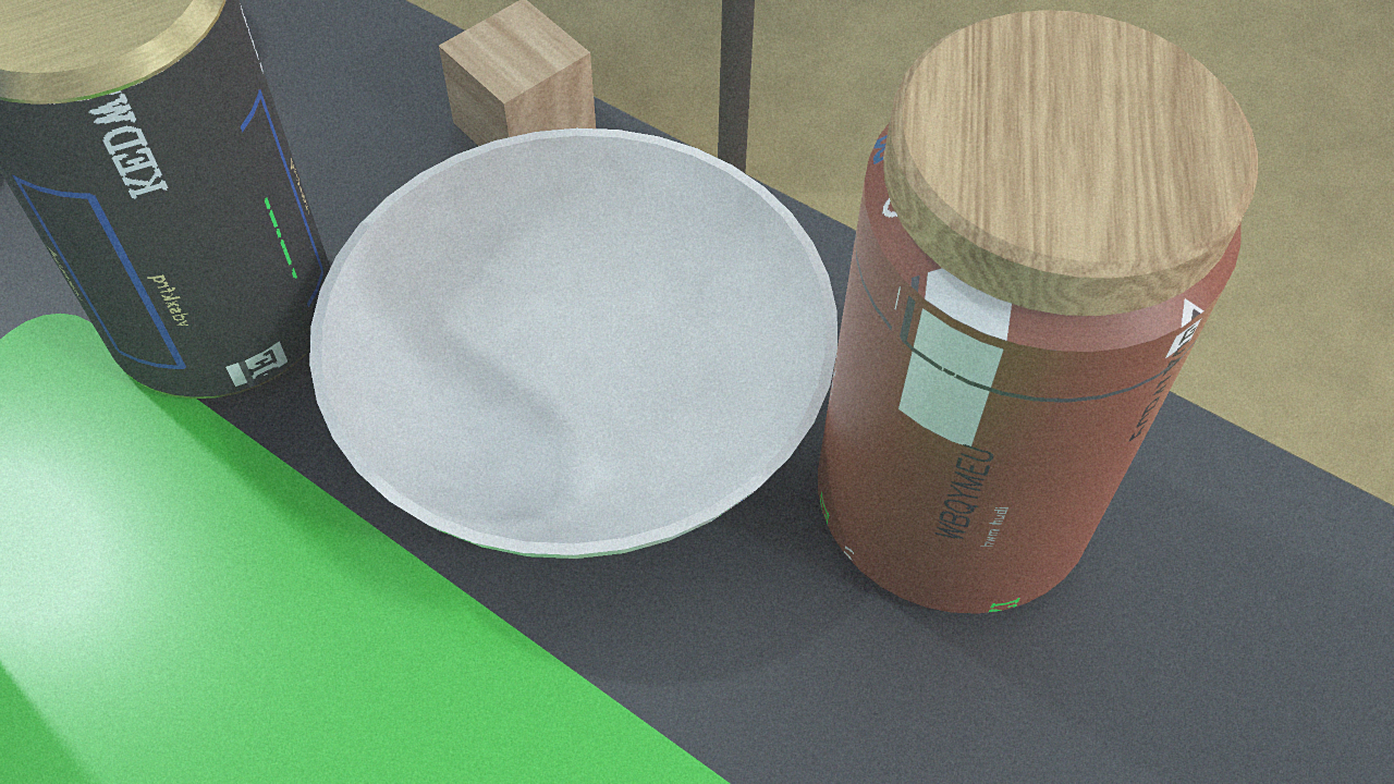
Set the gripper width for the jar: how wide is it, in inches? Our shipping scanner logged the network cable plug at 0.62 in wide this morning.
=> 2.7 in
